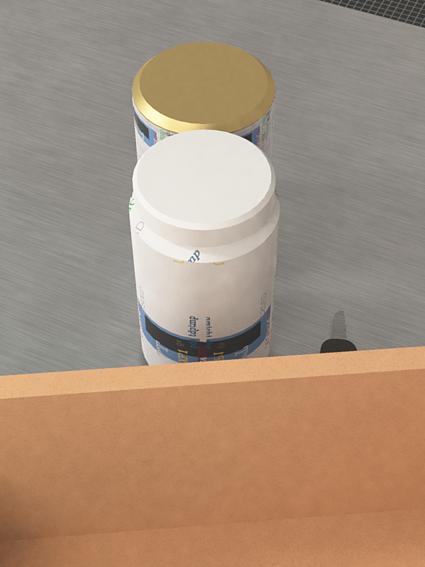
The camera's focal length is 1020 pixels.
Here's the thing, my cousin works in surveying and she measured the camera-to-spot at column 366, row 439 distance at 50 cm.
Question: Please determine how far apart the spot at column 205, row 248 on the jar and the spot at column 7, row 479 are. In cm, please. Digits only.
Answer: 15

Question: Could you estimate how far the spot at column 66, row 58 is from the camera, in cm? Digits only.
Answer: 82.2

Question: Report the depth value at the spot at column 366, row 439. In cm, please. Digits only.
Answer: 50

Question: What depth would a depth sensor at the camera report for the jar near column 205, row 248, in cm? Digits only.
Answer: 51.7

